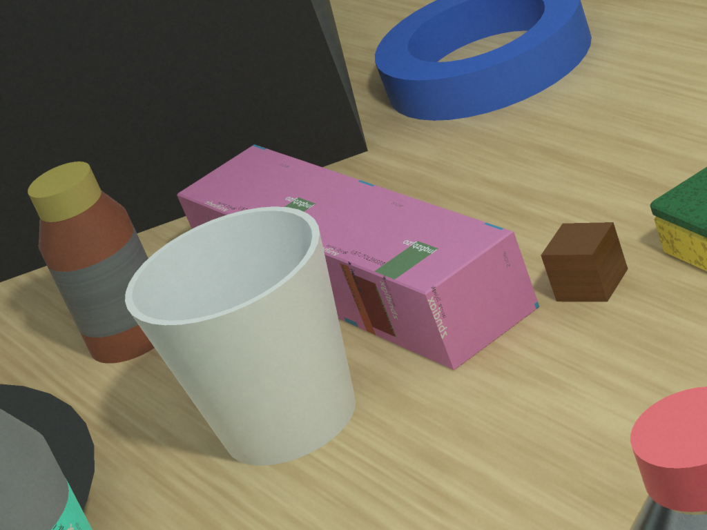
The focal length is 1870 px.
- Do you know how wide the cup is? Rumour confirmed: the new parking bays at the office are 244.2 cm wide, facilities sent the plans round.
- 7.1 cm
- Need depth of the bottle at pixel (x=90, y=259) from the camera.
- 83.6 cm
